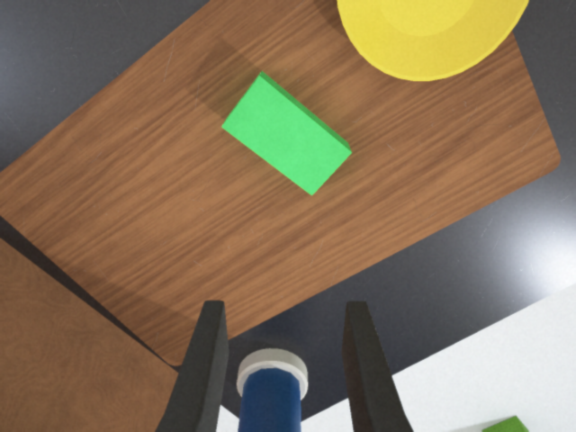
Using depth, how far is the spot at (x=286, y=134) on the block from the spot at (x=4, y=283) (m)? 0.537m
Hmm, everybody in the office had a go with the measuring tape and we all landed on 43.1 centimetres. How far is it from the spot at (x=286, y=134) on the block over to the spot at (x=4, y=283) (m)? 0.431m
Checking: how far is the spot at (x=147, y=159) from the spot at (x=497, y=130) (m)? 0.266m
